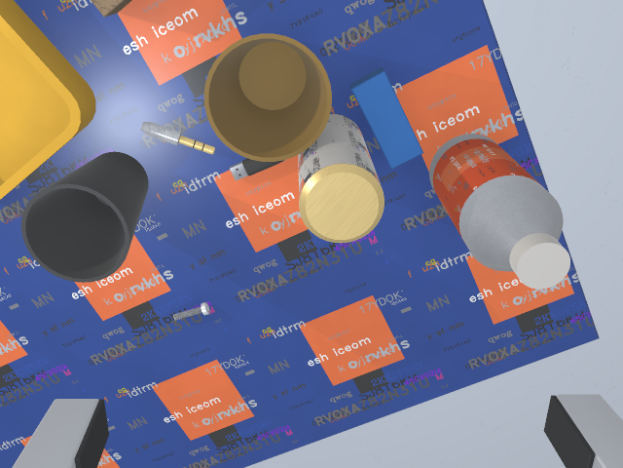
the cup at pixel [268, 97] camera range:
18.6 inches
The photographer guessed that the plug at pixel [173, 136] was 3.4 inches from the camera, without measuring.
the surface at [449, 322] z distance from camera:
22.4 inches
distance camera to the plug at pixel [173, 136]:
18.7 inches
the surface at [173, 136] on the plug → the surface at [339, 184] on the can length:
6.9 inches
